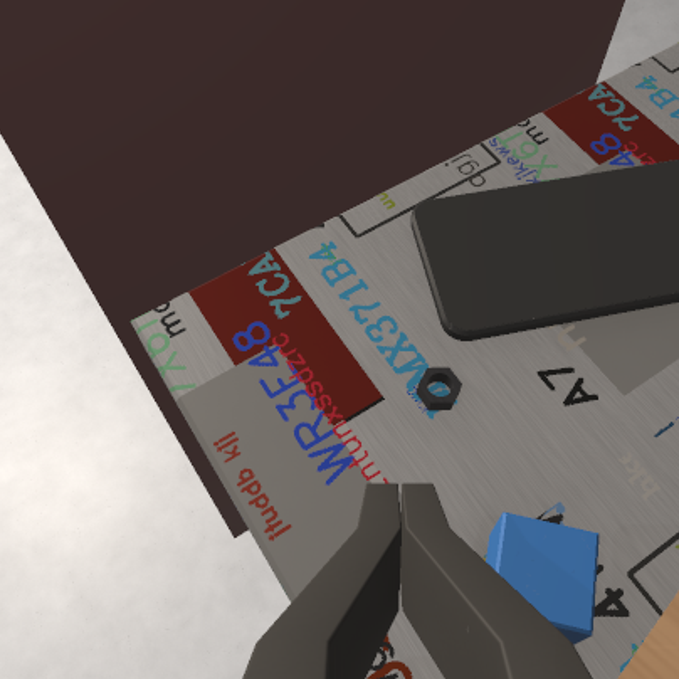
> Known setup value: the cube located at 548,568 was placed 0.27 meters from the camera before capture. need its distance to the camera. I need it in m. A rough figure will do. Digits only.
0.27
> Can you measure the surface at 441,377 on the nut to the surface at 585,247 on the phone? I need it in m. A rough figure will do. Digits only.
0.11
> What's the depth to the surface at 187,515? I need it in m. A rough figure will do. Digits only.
1.35
